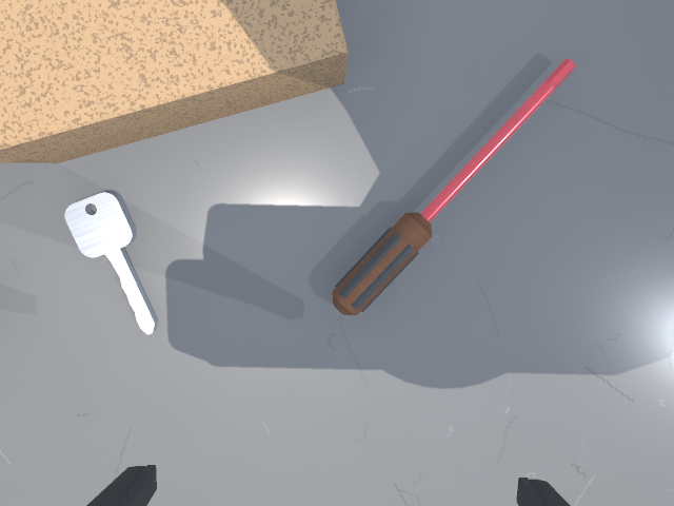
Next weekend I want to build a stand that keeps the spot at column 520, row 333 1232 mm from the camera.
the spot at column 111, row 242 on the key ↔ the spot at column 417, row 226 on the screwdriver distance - 107 mm
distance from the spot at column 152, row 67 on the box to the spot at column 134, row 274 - 83 mm
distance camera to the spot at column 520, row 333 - 181 mm
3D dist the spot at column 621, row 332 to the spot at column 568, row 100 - 87 mm
